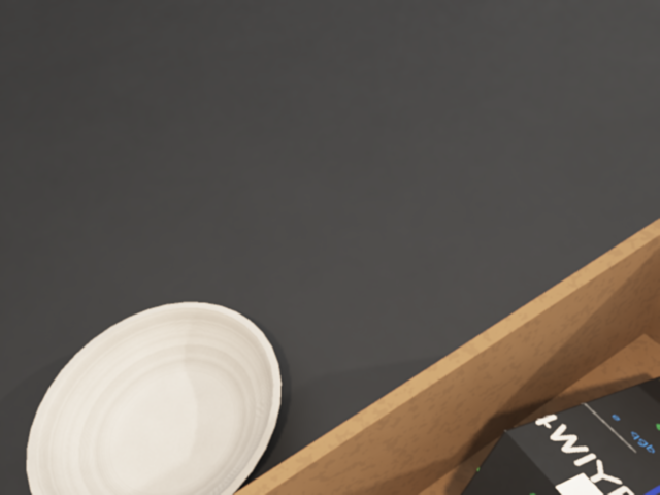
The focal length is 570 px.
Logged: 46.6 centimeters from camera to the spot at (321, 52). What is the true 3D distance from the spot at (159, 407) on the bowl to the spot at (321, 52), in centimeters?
31.9 centimeters

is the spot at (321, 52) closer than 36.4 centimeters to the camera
no

